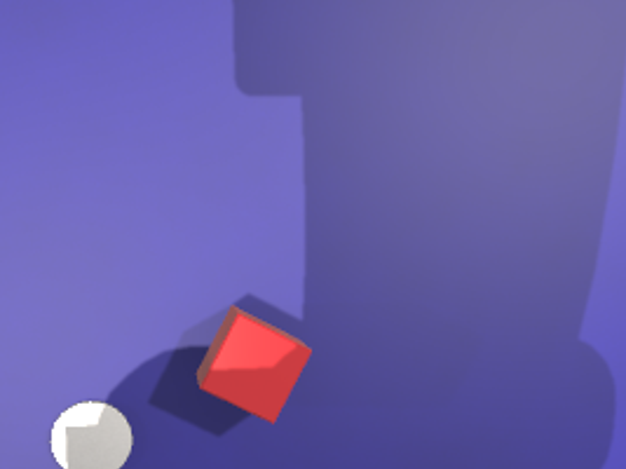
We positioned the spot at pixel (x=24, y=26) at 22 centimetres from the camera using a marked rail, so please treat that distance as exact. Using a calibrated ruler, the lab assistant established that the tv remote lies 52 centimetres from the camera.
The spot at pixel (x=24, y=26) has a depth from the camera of 22 centimetres.
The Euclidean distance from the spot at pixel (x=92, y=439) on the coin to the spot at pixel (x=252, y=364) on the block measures 6 centimetres.
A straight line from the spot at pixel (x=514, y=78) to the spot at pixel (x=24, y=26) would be 14 centimetres long.
